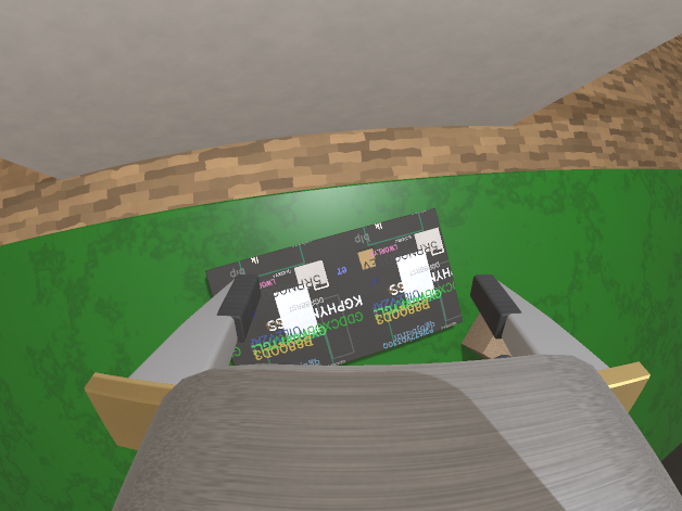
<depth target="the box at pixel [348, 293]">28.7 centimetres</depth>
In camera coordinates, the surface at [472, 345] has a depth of 30.4 centimetres.
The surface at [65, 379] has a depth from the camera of 26.5 centimetres.
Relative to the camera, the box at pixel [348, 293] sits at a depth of 28.7 centimetres.
